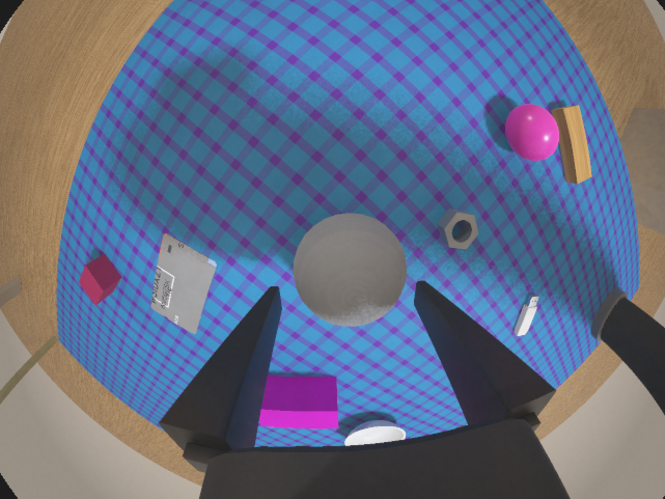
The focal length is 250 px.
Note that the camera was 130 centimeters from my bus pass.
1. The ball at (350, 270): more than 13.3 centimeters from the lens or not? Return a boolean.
false
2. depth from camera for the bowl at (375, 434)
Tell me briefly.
I'd estimate 26.1 centimeters.
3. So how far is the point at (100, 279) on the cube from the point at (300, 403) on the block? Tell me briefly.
Straight line: 21.7 centimeters.
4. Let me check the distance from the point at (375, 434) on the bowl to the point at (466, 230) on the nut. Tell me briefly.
~27.3 centimeters
